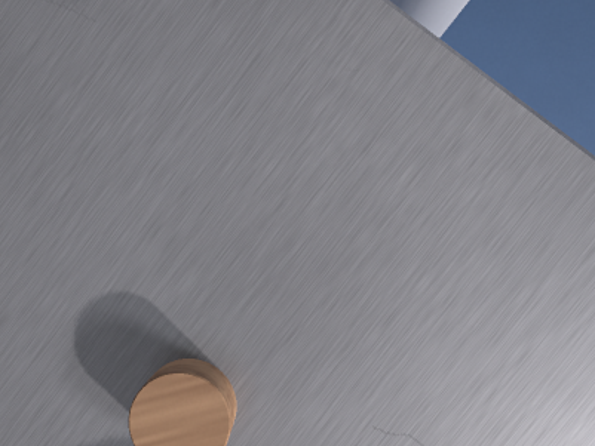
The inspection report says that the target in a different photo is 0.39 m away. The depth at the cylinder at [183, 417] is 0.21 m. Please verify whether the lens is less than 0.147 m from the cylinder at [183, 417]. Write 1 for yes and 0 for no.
0

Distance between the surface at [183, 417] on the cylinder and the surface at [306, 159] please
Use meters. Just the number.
0.095

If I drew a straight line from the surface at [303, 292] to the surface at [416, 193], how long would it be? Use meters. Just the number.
0.051

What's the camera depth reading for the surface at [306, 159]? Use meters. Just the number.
0.229

